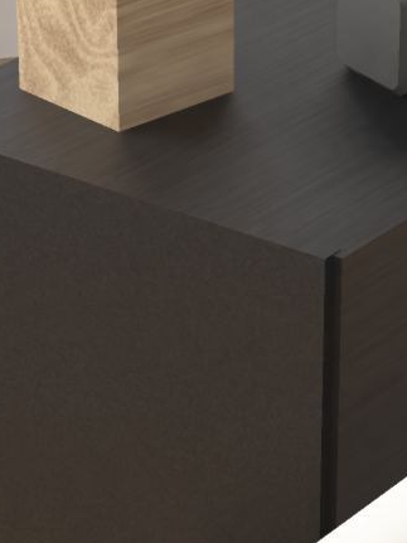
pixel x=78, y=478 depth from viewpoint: 0.959m
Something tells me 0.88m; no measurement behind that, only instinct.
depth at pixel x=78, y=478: 0.959m
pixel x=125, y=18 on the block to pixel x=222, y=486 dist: 0.161m
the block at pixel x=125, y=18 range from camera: 0.928m
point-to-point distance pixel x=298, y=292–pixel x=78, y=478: 0.137m
